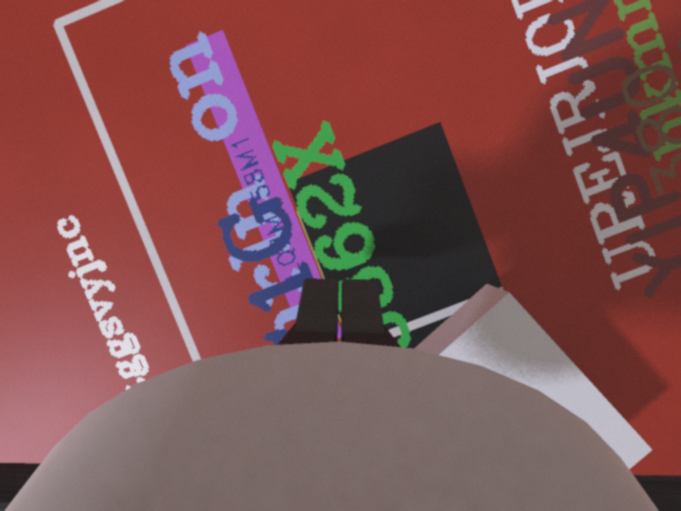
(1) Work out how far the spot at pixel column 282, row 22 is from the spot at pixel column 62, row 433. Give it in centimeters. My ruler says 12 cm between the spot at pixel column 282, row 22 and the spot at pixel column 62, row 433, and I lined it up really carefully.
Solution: 12 cm, going by the figure you gave.
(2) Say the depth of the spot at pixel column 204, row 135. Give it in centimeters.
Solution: 10.7 cm from the camera.
